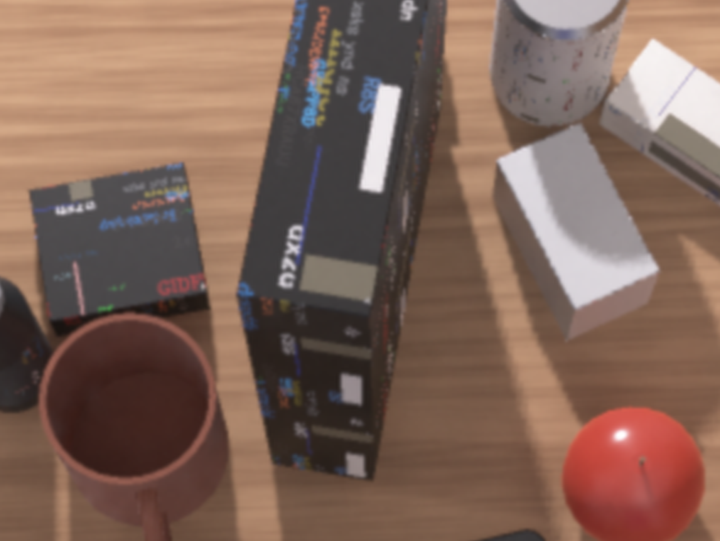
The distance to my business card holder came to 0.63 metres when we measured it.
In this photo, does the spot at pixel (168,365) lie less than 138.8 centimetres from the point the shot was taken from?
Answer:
yes
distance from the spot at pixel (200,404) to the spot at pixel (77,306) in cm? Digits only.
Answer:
8.2
